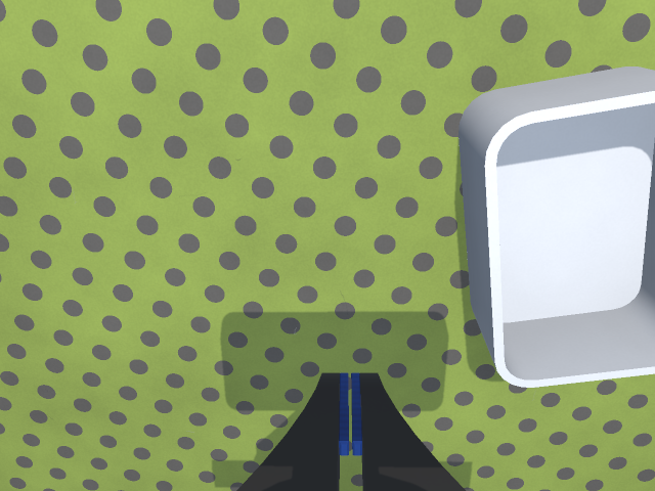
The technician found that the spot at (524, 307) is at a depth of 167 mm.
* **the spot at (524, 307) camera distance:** 167 mm
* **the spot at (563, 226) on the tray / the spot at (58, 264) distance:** 161 mm
